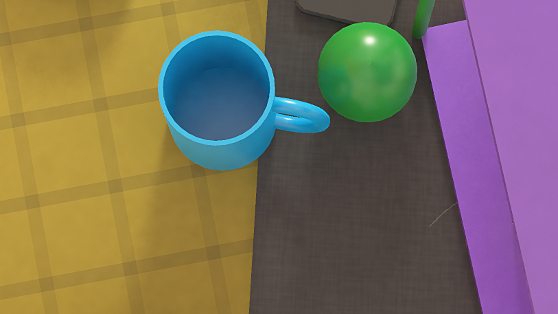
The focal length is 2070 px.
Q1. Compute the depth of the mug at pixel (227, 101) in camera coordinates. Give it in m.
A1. 1.406 meters

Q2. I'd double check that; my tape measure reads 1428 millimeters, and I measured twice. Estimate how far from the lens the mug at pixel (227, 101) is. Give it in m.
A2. 1.428 meters

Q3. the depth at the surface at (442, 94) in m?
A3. 1.422 meters

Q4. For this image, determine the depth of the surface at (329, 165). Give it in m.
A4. 1.424 meters

